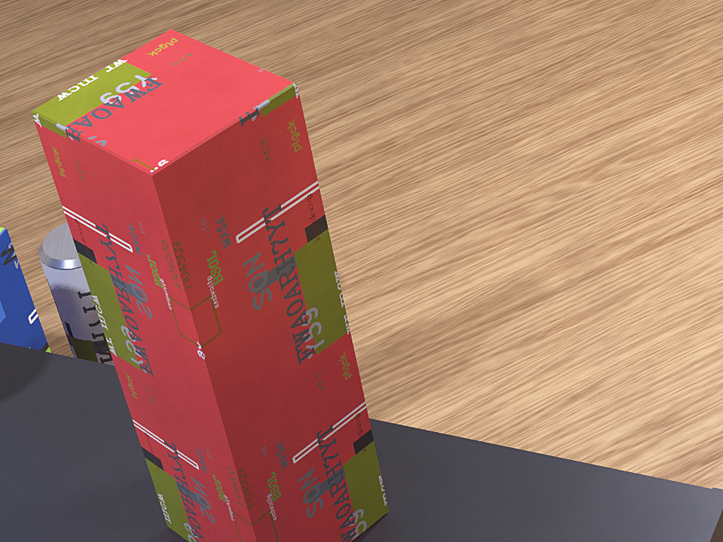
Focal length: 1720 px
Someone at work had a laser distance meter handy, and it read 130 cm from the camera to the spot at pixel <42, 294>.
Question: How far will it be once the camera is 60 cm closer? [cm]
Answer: That comes to 70 cm.

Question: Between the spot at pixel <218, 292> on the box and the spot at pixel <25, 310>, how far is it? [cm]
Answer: It comes to 44.5 cm.

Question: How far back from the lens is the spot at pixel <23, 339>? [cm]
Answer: 104.2 cm.

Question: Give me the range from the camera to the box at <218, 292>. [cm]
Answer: The depth is 62.1 cm.

